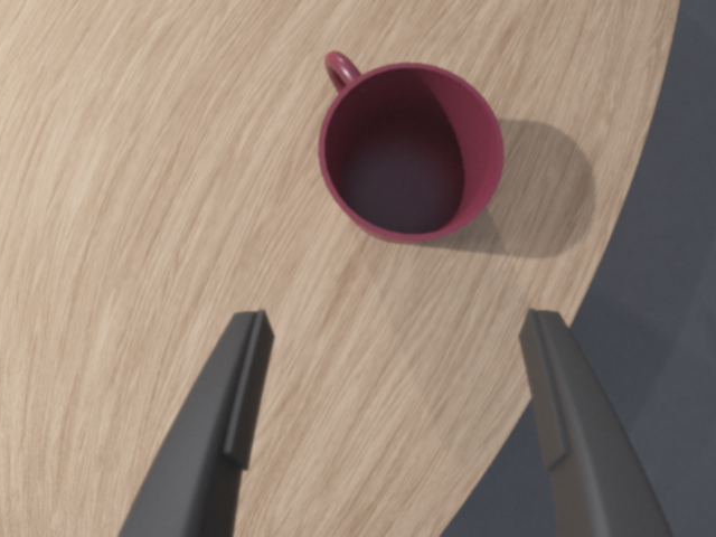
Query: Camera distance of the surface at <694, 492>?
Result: Around 919 mm
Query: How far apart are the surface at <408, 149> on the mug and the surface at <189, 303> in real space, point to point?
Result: Around 193 mm
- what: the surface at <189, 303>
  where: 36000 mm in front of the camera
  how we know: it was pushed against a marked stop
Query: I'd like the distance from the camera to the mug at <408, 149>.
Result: Around 263 mm
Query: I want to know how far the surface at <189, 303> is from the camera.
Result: I think there's been a mix-up: it looks like 281 mm, not 36000 mm.
